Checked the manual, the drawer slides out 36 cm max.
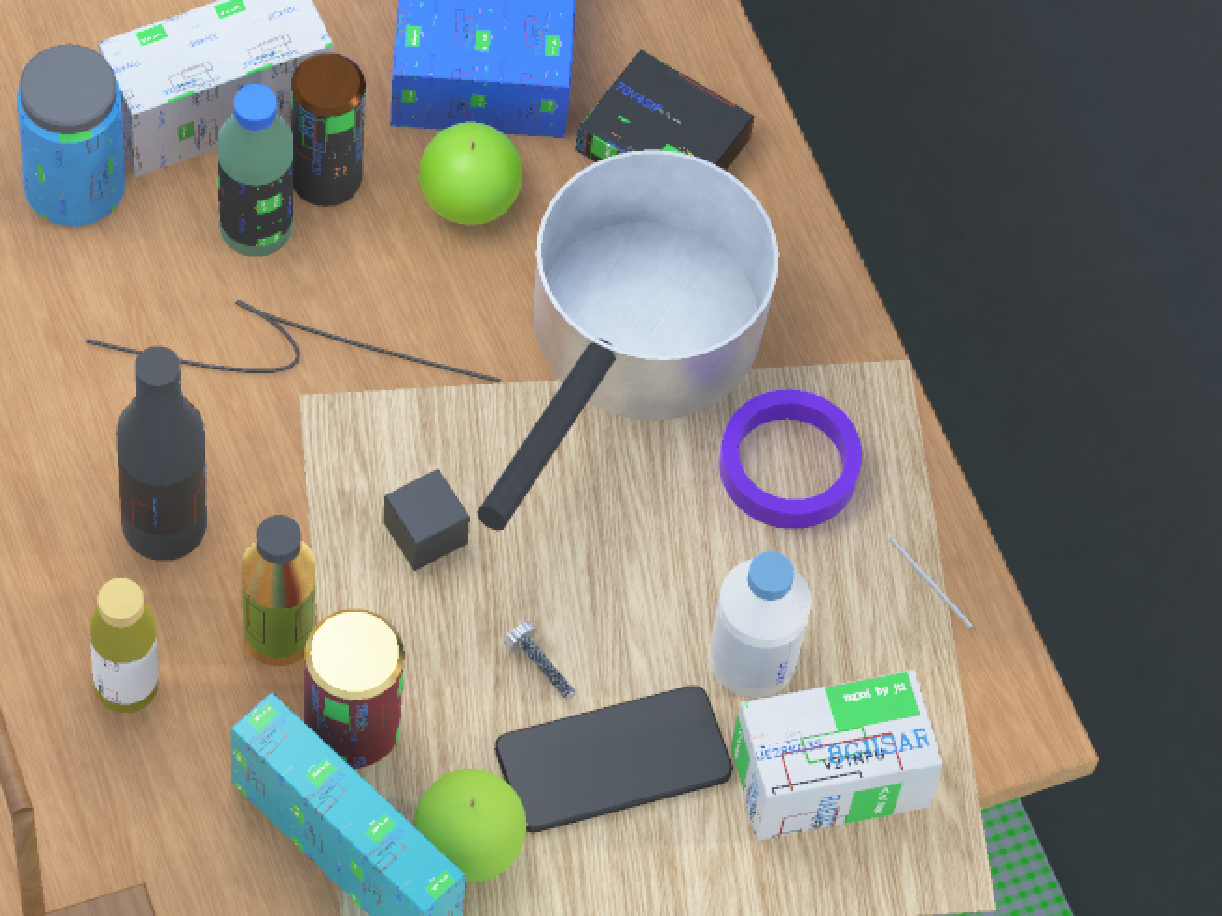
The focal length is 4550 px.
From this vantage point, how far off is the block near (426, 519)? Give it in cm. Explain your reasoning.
Actual size ≈ 5.2 cm
Opposite edges: (392, 536), (459, 502)
Apparent size = √((459 − 392)² + (536 − 502)²) = 75 px
Depth = focal length × actual size ÷ apparent size = 4550 × 5.2 ÷ 75 = 315.5 cm
